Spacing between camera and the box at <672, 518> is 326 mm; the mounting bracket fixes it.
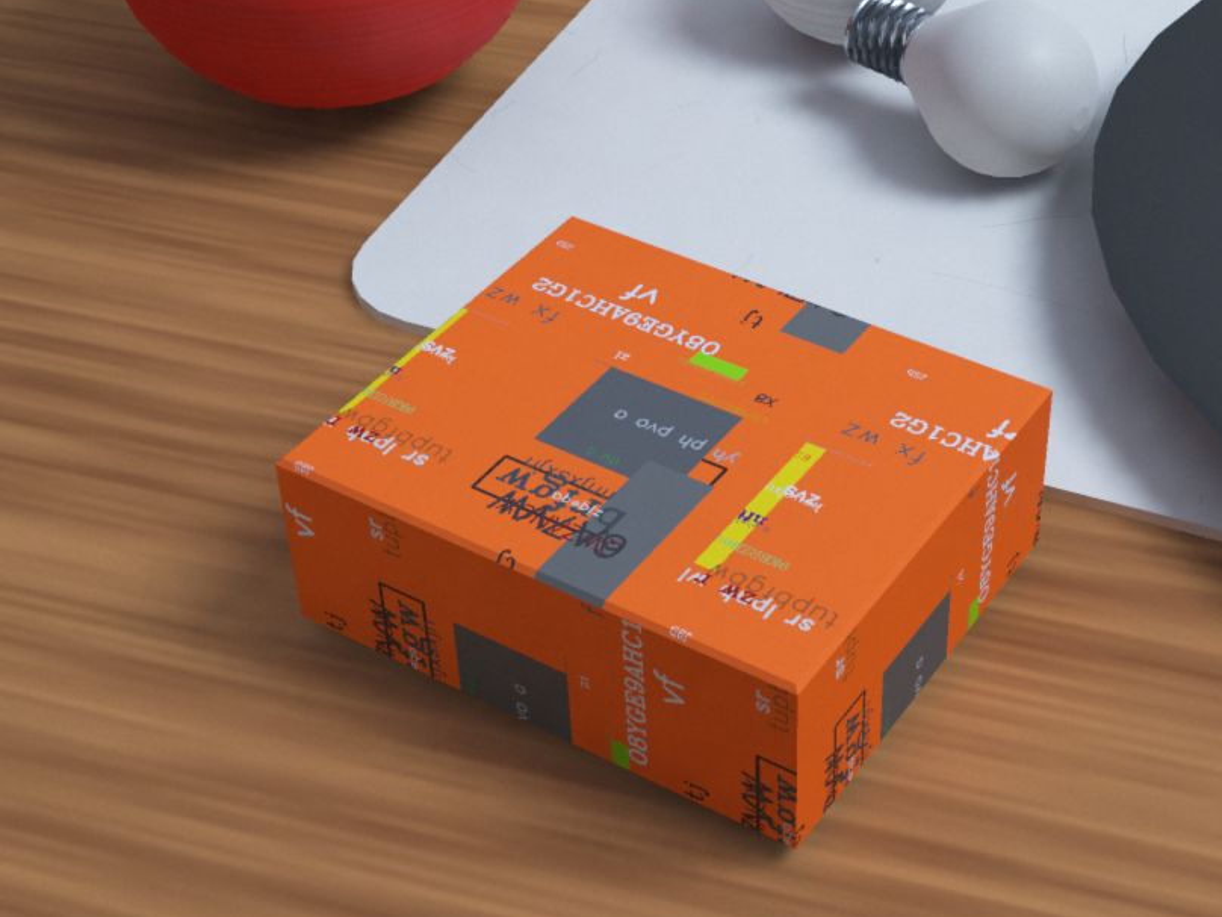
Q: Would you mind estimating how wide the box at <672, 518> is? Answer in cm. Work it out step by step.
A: Depth = 32.6 cm (your figure)
Edge pixels: (391, 367), (961, 637)
Span in pixels = √((961 - 391)² + (637 - 367)²) = 631 px
Focal length ≈ 2360 px
Physical span = depth · span in pixels / focal length = 32.6 · 631 / 2360 = 8.7 cm
